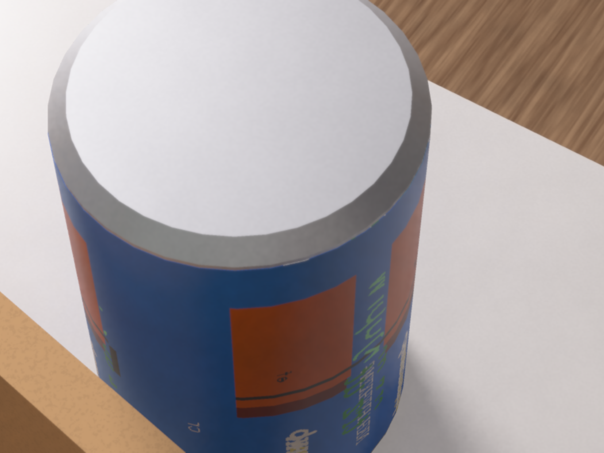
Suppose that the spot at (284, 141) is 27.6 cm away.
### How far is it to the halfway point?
Going by the figure you gave, it's 13.8 cm.

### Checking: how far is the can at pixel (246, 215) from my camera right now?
That's 26.8 cm.

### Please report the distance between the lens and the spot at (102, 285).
It's 29.1 cm away.

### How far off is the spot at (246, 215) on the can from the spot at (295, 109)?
I get 2.3 cm.

